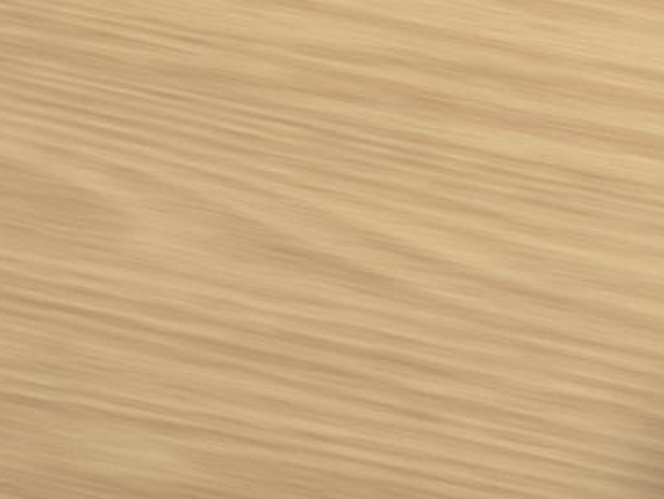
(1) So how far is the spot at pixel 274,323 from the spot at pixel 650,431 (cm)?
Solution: About 11.3 centimeters.
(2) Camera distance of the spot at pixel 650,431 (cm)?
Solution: About 71.9 centimeters.
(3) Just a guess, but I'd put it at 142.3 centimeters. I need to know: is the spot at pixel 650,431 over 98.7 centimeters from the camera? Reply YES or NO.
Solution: NO.
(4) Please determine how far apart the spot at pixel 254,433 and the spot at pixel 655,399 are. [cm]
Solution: About 11.3 centimeters.
